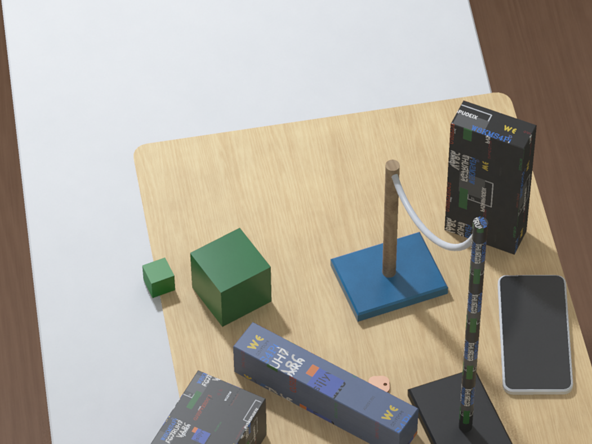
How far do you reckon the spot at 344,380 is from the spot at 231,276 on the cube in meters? 0.17 m
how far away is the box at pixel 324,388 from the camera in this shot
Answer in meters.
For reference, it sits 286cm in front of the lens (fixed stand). 2.86 m
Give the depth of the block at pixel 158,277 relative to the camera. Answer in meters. 2.97 m
